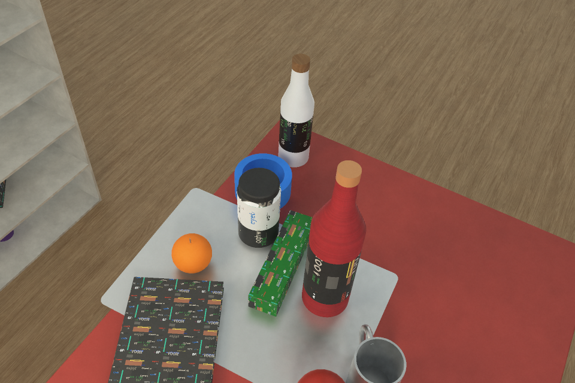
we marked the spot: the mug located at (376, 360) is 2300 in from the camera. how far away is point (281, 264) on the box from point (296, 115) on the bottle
Approximately 10.5 in.
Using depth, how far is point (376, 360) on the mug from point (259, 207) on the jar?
Approximately 11.3 in.
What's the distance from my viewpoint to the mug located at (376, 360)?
That 2300 in doesn't fit this picture. I'd estimate 32.5 in.
